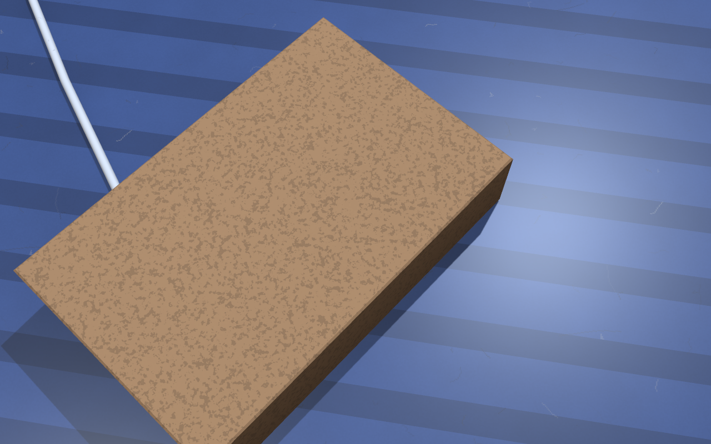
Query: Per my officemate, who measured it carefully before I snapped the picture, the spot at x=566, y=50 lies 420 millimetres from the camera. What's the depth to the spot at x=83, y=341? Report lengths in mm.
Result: 310
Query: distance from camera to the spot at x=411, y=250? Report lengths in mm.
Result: 327
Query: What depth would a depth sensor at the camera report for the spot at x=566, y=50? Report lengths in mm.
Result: 420
